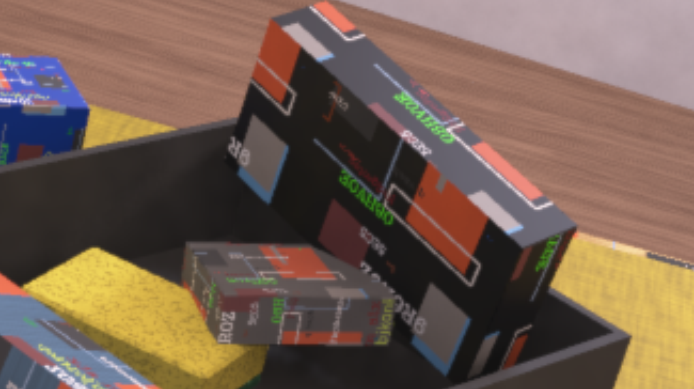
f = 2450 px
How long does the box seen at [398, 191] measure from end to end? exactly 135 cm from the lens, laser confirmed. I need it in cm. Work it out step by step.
Distance ≈ 135.0 cm (your figure)
Edge pixels: (255, 72), (532, 319)
Size in pixels = √((532 - 255)² + (319 - 72)²) = 371 px
Physical size = distance · size in pixels / focal length = 135.0 · 371 / 2450 = 20.4 cm
